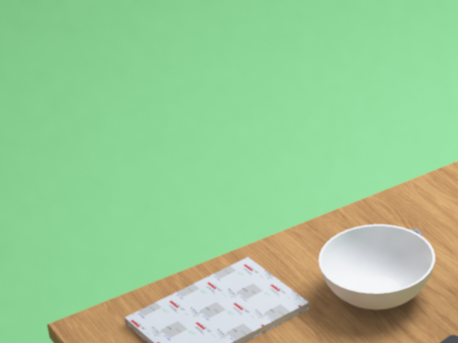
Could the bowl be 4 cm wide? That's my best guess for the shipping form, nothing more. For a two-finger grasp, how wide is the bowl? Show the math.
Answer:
Distance ≈ 231.9 cm
Edges: (320, 267), (433, 267)
Size in the image = 433 - 320 = 113 px
Focal length ≈ 1500 px
Actual size = distance × size in the image / focal length = 231.9 × 113 / 1500 = 17.5 cm
